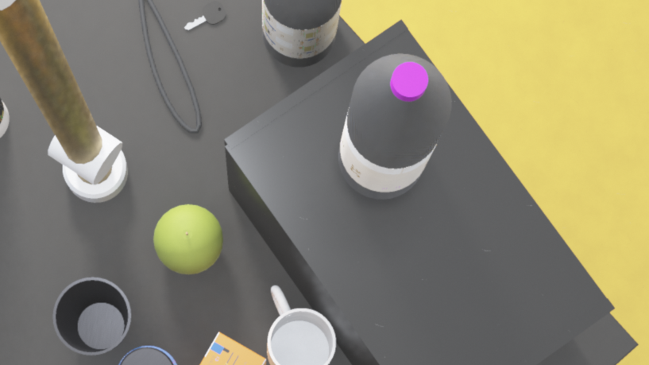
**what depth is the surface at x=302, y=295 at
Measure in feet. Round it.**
6 ft.

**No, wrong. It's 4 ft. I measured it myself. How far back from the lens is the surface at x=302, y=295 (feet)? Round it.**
4 ft.

